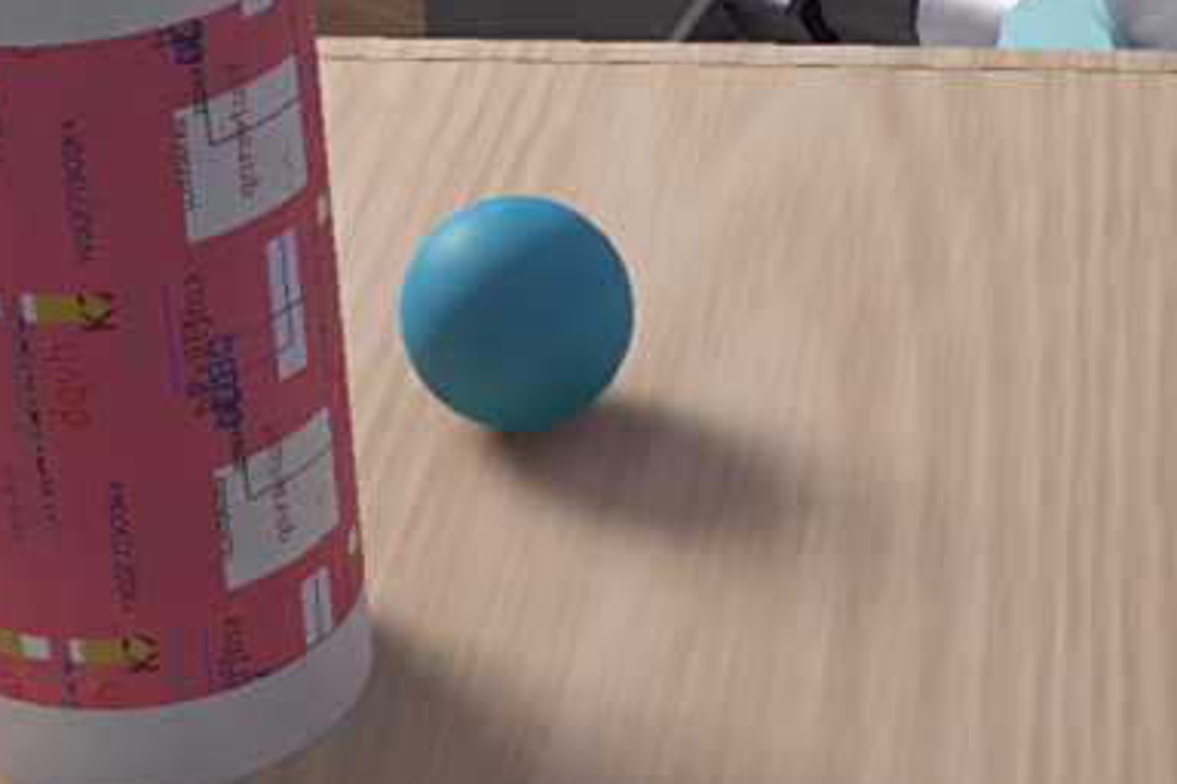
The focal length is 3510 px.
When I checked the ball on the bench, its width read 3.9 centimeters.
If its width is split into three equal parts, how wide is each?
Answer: 1.3 centimeters
